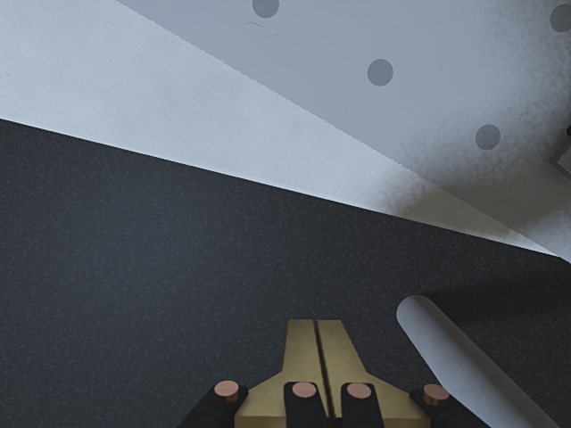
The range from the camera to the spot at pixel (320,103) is 4.9 in.
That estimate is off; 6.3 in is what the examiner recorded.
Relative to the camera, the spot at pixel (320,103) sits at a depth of 6.3 in.
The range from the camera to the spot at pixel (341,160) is 6.5 in.
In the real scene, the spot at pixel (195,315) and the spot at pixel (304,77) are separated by 38.9 in, point to point.
